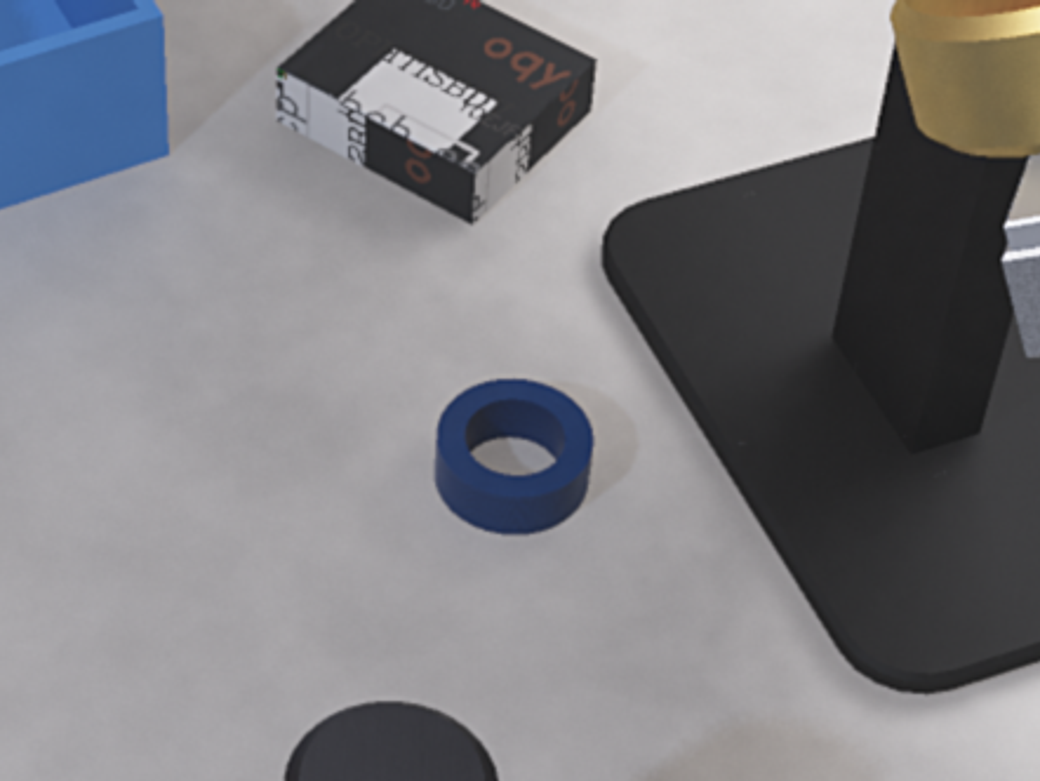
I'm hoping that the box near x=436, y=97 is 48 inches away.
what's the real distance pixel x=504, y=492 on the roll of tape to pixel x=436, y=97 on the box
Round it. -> A string stretched from pixel x=504, y=492 on the roll of tape to pixel x=436, y=97 on the box would measure 7 inches.
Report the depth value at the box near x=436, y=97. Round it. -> The distance from the camera to the box near x=436, y=97 is 40 inches.
